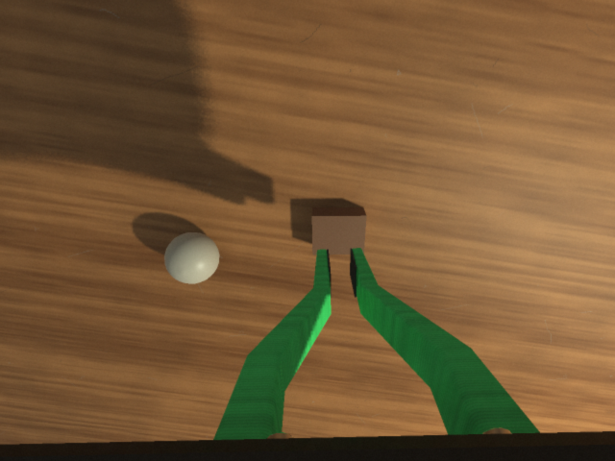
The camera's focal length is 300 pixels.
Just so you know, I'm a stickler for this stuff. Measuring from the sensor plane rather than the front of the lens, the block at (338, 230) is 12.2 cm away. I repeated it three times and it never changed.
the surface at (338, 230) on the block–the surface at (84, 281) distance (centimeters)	13
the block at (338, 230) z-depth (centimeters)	12.2
